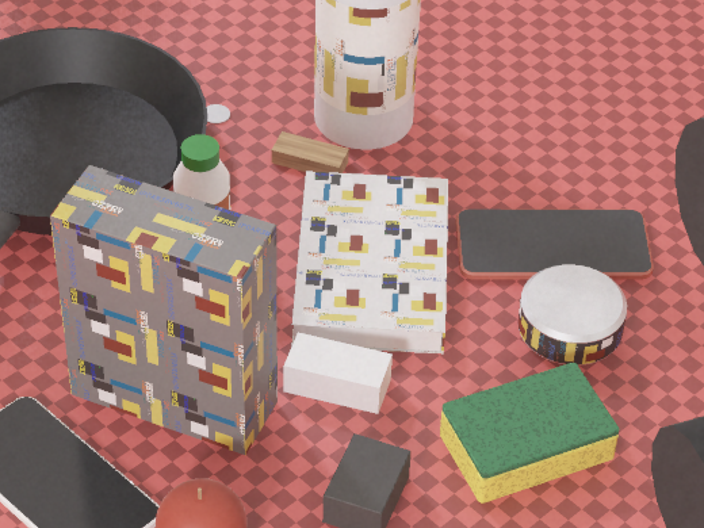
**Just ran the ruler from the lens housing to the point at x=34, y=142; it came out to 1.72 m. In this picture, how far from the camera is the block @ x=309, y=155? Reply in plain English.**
That's 1.7 m.

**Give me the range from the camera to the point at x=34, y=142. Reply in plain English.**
That's given as 1.72 m.

